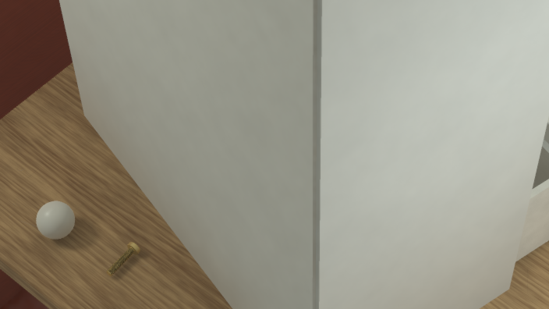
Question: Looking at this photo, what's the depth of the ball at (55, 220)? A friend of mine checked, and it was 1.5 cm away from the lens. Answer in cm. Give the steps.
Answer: 1.5 cm can't be right, so I'll go by the picture.
Actual size ≈ 4.2 cm
Edge pixels: (36, 220), (74, 220)
Size in pixels = 74 - 36 = 38 px
Focal length ≈ 1310 px
Distance = focal length * actual size / size in pixels = 1310 * 4.2 / 38 = 144.8 cm
